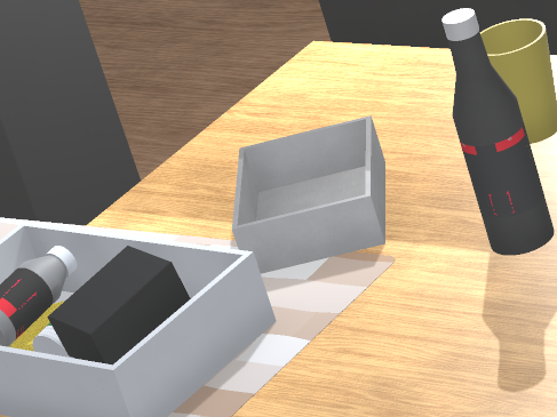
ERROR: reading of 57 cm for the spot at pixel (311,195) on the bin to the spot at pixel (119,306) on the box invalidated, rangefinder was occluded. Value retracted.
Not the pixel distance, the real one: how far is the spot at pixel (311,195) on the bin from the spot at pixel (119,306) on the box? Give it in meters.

The 3D distance between the spot at pixel (311,195) on the bin and the spot at pixel (119,306) on the box comes to 0.36 m.

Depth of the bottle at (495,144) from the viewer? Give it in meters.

The bottle at (495,144) has a depth from the camera of 2.82 m.

